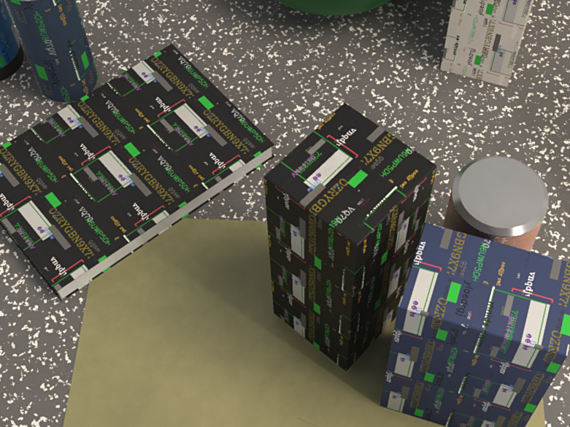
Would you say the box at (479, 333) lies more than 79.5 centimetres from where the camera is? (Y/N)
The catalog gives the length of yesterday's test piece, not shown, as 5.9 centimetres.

N

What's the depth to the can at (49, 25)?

Roughly 75.5 centimetres

